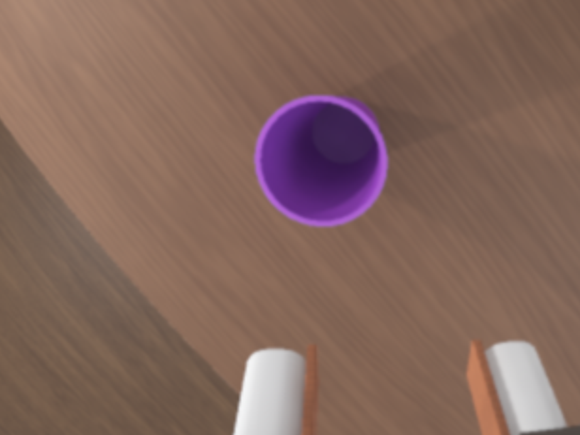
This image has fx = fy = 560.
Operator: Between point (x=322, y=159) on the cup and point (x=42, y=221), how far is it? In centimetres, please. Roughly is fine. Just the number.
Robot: 131
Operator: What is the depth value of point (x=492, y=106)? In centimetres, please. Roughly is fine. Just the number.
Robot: 39
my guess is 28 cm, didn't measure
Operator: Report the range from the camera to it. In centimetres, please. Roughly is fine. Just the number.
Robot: 39
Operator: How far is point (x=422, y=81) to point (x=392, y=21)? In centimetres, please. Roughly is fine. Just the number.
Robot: 5
